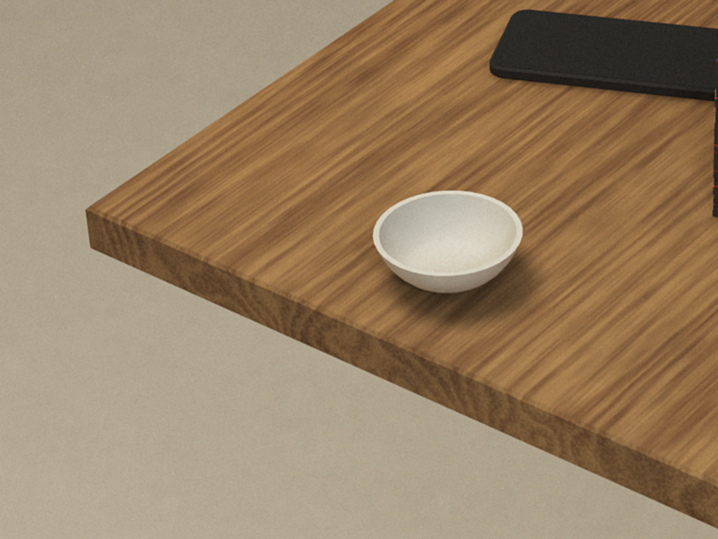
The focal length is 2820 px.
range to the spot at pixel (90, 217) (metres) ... 1.6
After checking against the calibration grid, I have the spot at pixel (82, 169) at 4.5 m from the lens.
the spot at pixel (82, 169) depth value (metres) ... 4.5
